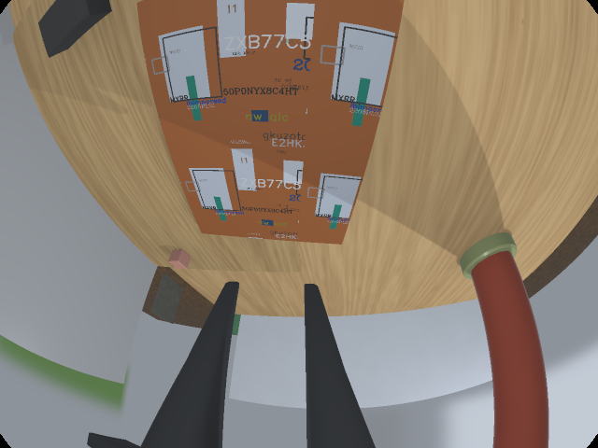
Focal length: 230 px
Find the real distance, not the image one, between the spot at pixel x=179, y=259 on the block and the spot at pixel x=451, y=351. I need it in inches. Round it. 24
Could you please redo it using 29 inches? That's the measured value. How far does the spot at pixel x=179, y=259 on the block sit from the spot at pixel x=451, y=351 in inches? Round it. 29
